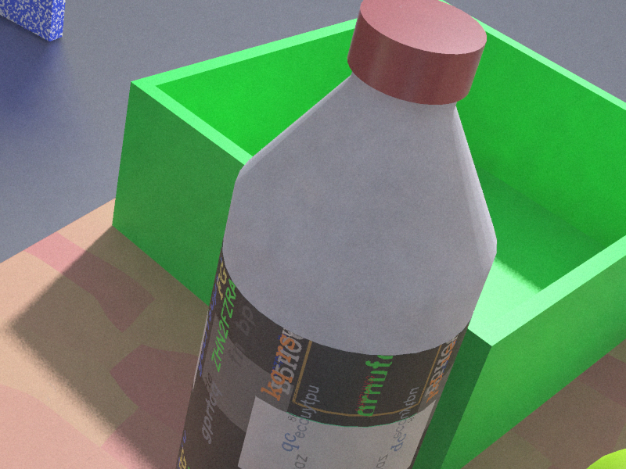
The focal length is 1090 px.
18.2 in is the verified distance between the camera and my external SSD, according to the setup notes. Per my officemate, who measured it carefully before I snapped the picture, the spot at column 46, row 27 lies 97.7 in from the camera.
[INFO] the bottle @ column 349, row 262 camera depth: 10 in
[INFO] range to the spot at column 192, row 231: 16.6 in
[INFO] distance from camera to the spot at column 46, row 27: 97.7 in
